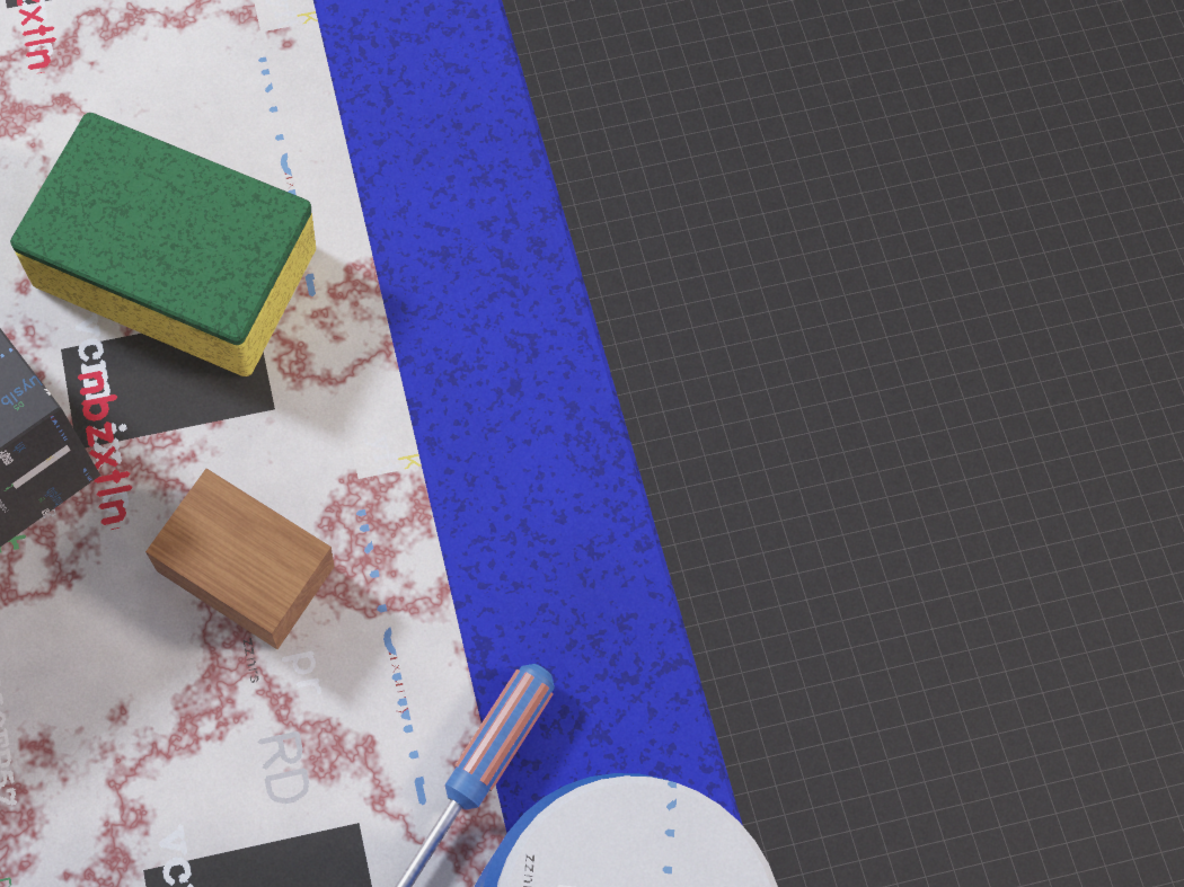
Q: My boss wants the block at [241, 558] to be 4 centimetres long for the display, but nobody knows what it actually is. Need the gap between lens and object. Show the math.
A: Real size ≈ 5.5 cm
Edge pixels: (174, 513), (309, 601)
Apparent size = √((309 − 174)² + (601 − 513)²) = 161 px
Focal length ≈ 1590 px
Distance from the camera = focal length × real size / apparent size = 1590 × 5.5 / 161 = 54.3 cm
